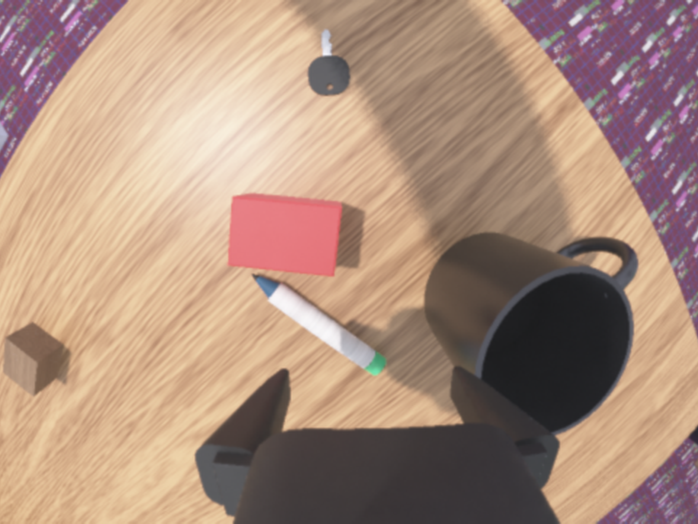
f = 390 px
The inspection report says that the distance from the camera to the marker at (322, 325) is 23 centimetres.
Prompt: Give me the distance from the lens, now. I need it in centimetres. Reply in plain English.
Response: The depth is 23 centimetres.

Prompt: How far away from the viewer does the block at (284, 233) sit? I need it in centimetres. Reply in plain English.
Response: That's 18.4 centimetres.

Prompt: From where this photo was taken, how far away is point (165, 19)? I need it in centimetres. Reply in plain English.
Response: That's 19.9 centimetres.

